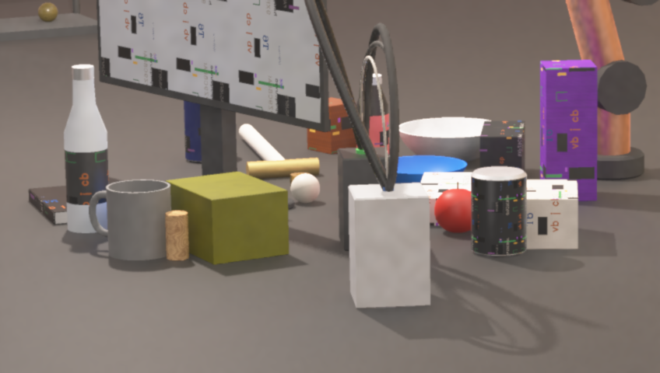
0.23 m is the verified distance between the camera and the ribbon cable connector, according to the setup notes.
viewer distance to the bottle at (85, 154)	3.5 m
